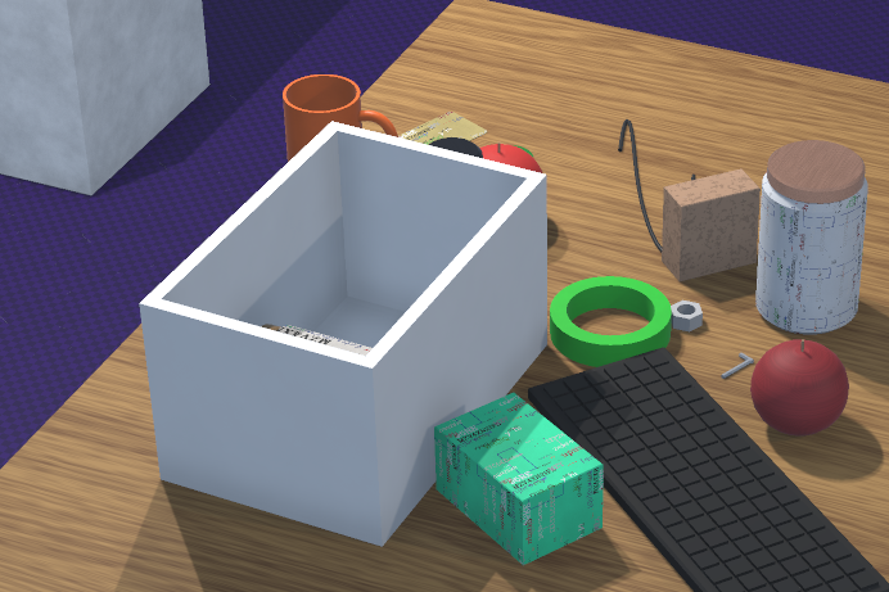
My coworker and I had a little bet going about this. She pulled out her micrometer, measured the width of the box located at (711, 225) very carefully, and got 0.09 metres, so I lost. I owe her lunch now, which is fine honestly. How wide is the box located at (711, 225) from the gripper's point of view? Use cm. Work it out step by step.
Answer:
Real span ≈ 9.0 cm, as given
No estimate is needed, so the answer is 9.0 cm.
